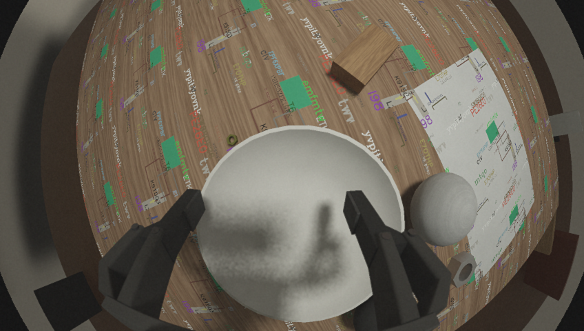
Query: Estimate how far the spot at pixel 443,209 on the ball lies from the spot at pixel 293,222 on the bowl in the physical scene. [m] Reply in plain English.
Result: It's about 0.129 m.
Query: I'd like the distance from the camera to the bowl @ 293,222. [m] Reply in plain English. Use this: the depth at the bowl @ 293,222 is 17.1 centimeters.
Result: The depth is 0.171 m.
